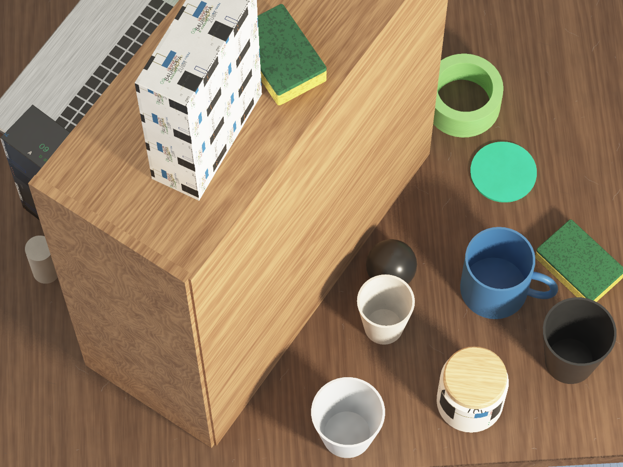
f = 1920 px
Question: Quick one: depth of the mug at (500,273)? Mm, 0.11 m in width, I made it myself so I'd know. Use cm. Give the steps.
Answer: Real span = 11.0 cm, as given
Edge pixels: (460, 288), (534, 256)
Span in pixels = sqrt((534 - 460)^2 + (288 - 256)^2) = 81 px
Distance from the camera = focal length * real span / span in pixels = 1920 * 11.0 / 81 = 260.7 cm
